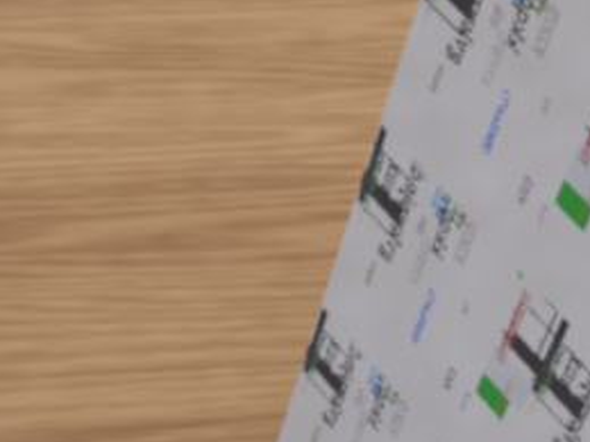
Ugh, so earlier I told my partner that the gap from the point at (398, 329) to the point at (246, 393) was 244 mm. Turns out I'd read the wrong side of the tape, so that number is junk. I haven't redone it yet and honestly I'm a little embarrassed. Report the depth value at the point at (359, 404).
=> Its depth is about 724 mm.
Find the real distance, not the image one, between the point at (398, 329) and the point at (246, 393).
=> I get 131 mm.
